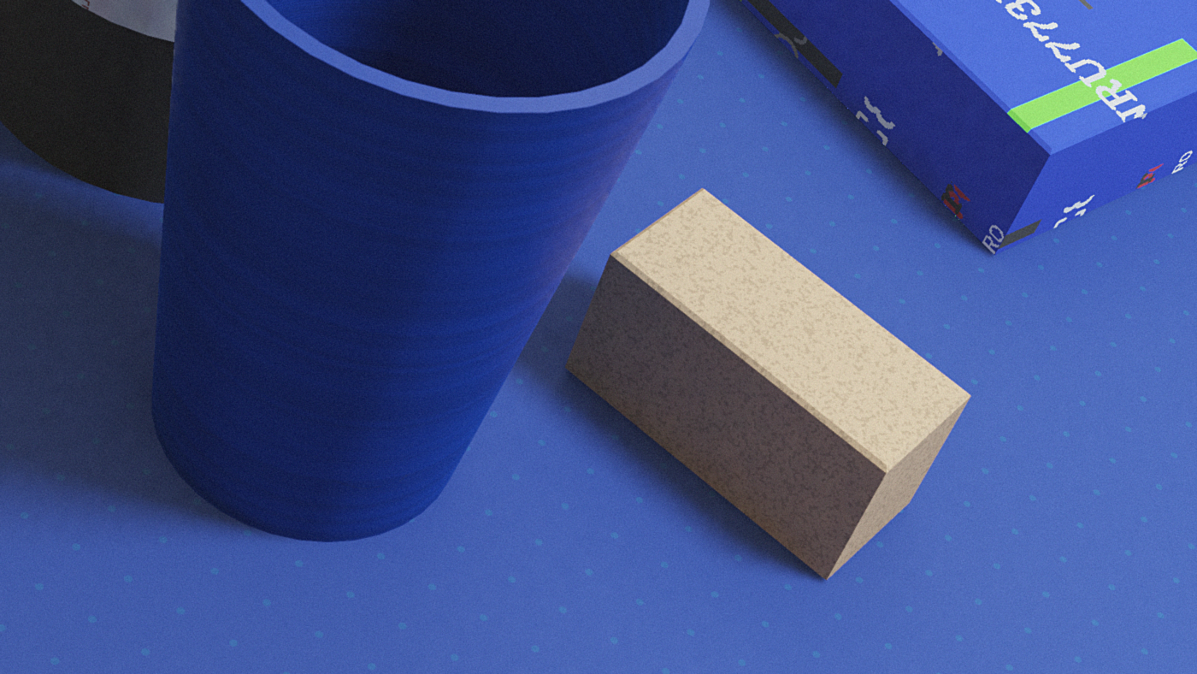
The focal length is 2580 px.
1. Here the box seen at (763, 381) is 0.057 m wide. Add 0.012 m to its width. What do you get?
0.069 m
